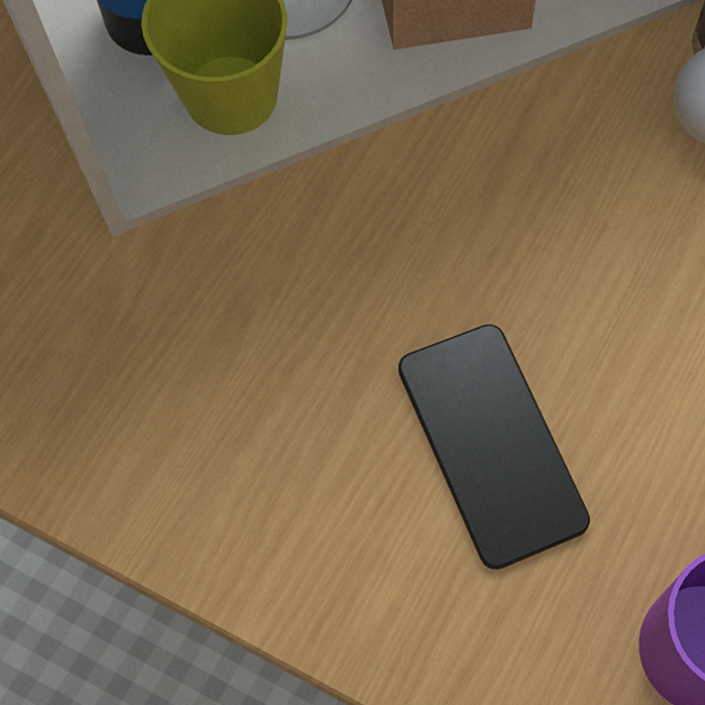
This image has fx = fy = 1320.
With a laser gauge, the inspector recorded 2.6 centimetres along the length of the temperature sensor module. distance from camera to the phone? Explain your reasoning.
True size ≈ 14.6 cm
Edges: (447, 339), (541, 551)
Size in pixels = √((541 − 447)² + (551 − 339)²) = 232 px
Depth = focal length × true size ÷ size in pixels = 1320 × 14.6 ÷ 232 = 83.1 cm
